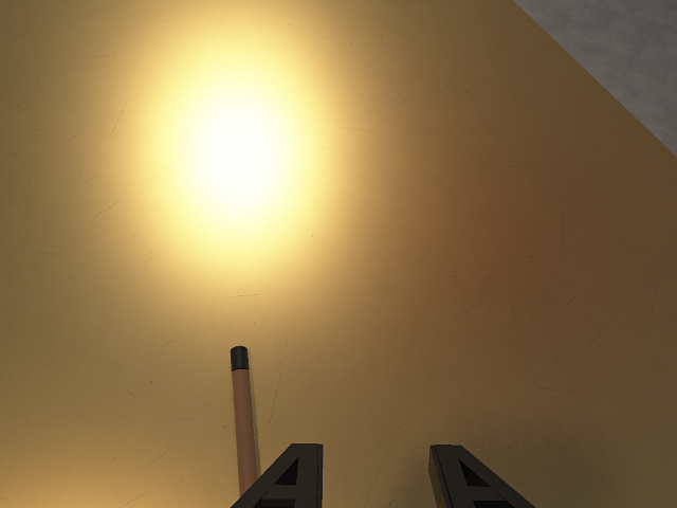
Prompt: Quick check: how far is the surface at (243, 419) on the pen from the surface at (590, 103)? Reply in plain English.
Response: As the crow flies, the surface at (243, 419) on the pen to the surface at (590, 103) is 13.4 in.

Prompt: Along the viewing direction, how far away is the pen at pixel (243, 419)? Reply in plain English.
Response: The pen at pixel (243, 419) has a depth from the camera of 11.6 in.

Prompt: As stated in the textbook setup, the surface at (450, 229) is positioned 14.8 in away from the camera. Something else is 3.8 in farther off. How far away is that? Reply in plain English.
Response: That would be 18.6 in.

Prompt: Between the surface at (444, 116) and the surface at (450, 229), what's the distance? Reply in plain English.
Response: Measured in 3D, the distance from the surface at (444, 116) to the surface at (450, 229) is 3.7 in.

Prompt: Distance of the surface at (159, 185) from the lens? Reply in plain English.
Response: The camera sees the surface at (159, 185) at a depth of 14.4 in.

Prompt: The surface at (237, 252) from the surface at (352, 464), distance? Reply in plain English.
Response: The 3D distance between the surface at (237, 252) and the surface at (352, 464) comes to 5.2 in.

